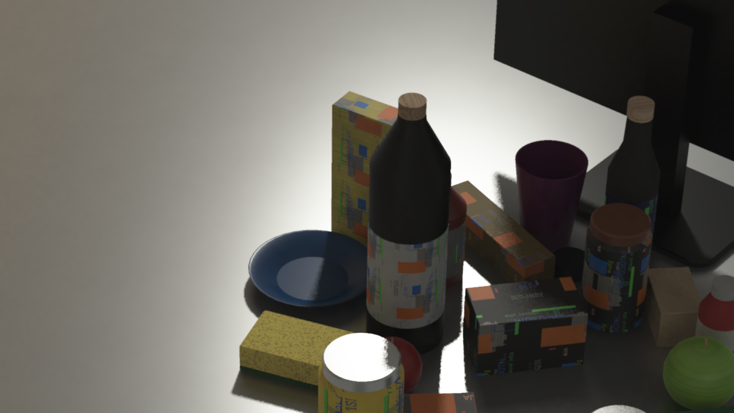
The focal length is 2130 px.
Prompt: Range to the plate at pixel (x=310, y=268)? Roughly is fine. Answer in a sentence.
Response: The plate at pixel (x=310, y=268) sits about 250 centimeters away.

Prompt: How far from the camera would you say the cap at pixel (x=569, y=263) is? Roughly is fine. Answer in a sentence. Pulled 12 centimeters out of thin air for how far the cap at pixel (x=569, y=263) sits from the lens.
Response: It's roughly 249 centimeters from the lens.

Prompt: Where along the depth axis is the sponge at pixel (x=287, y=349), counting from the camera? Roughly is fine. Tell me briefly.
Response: Looks like 233 centimeters.

